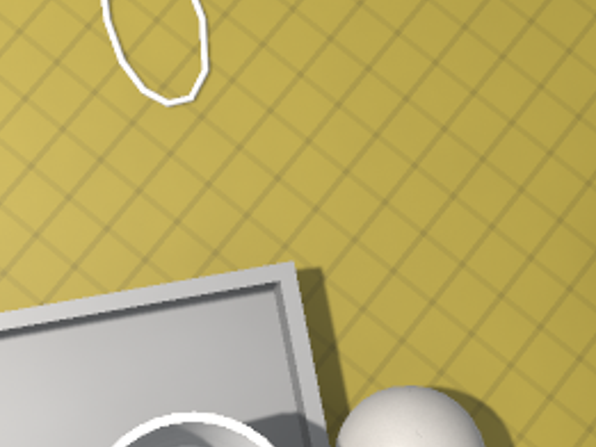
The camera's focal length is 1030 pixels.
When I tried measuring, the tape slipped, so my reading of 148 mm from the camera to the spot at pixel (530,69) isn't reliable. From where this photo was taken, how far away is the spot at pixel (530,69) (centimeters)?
46 cm

